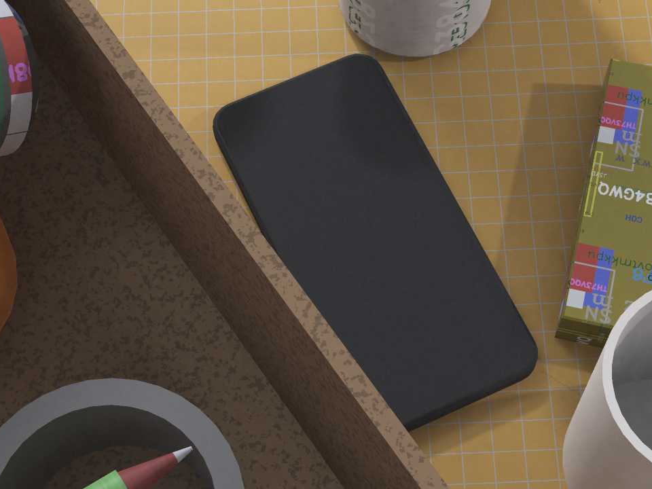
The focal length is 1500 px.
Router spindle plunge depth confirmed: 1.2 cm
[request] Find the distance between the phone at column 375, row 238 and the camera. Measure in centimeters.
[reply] 58.8 cm
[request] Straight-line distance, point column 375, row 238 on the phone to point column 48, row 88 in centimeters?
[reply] 15.3 cm
